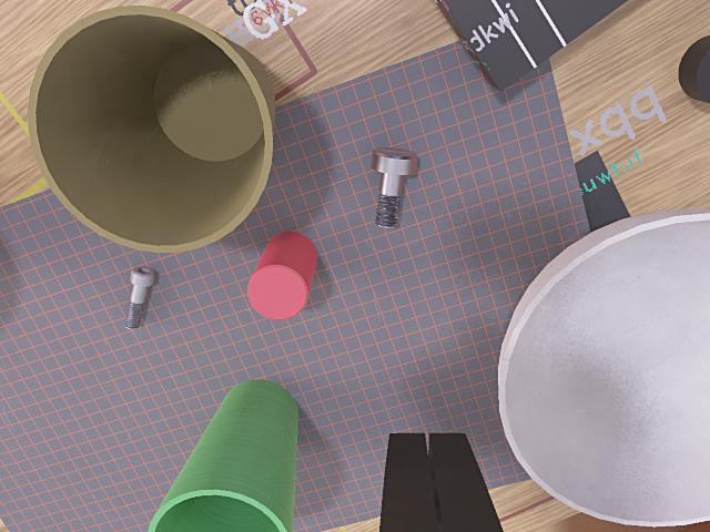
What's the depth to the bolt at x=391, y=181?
~32.5cm
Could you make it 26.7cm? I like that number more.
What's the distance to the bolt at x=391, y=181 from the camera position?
~32.5cm
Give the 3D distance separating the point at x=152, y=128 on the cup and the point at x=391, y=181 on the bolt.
~12.2cm
